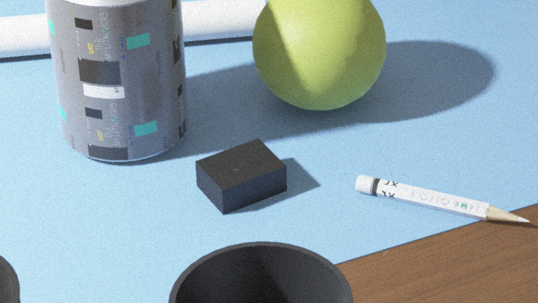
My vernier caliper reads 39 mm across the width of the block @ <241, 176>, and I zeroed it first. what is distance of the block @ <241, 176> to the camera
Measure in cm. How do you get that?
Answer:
True size = 3.9 cm (from the question)
Opposite edges: (201, 191), (280, 161)
Size in pixels = sqrt((280 - 201)**2 + (191 - 161)**2) = 85 px
Focal length ~ 1480 px
Distance = focal length * true size / size in pixels = 1480 * 3.9 / 85 = 67.9 cm
